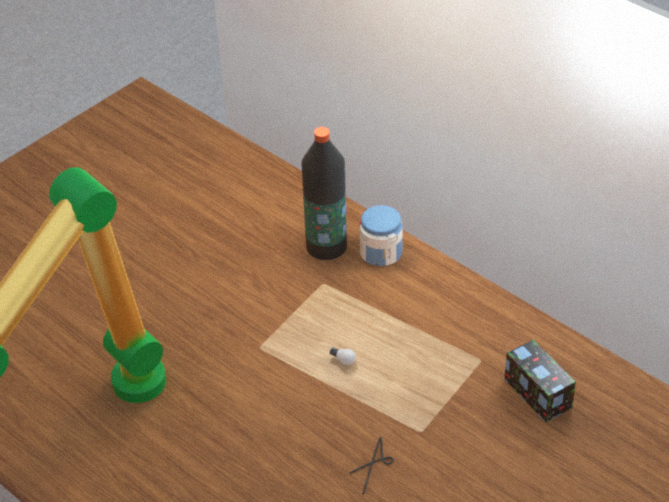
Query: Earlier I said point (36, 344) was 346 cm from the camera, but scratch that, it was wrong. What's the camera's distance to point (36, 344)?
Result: Its depth is about 284 cm.
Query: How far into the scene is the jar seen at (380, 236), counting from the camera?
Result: 292 cm or so.
